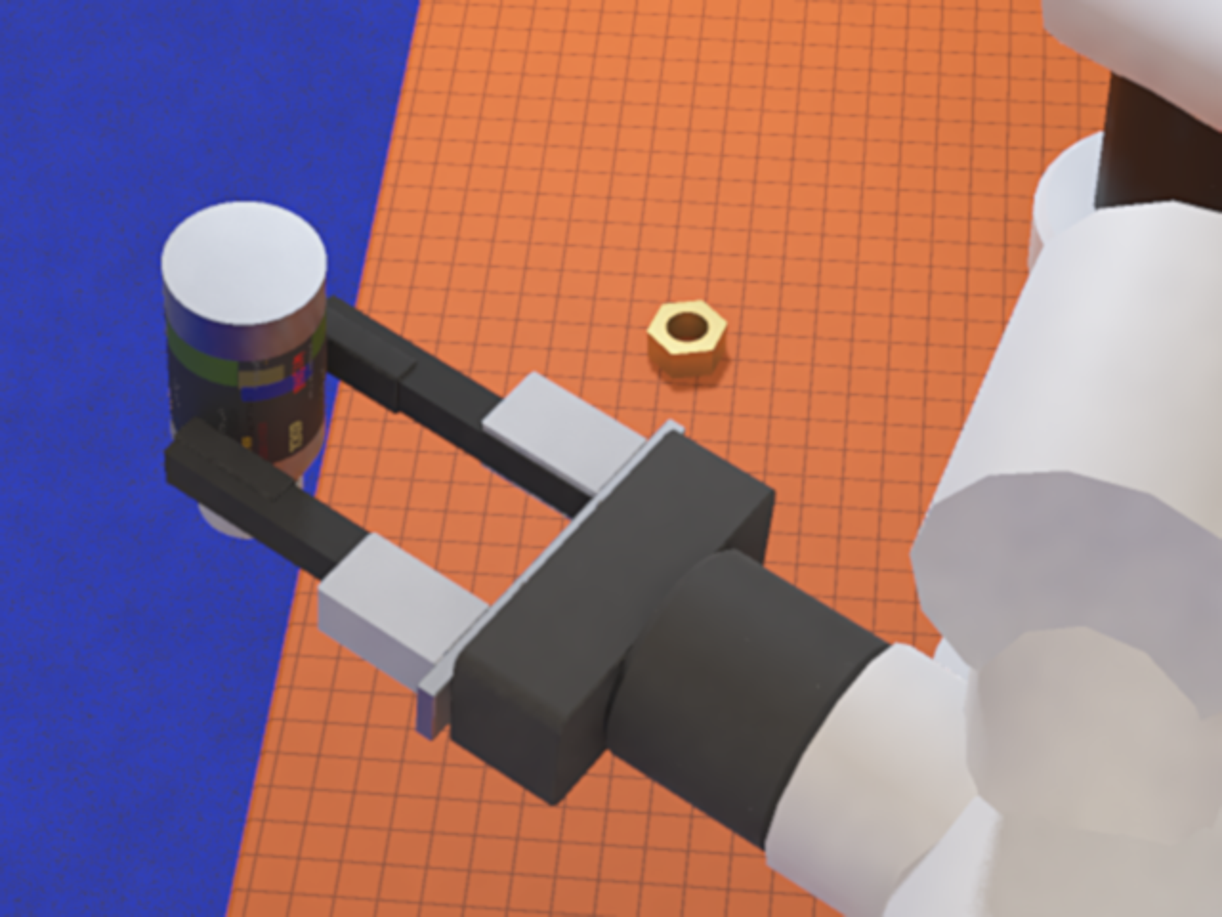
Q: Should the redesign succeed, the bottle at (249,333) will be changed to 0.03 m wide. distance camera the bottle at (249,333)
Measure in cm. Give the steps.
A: True size: about 4.2 cm
Edge pixels: (167, 344), (325, 344)
Apparent size = 325 - 167 = 158 px
Focal length: about 3280 px
Depth = focal length * true size / apparent size = 3280 * 4.2 / 158 = 87.2 cm
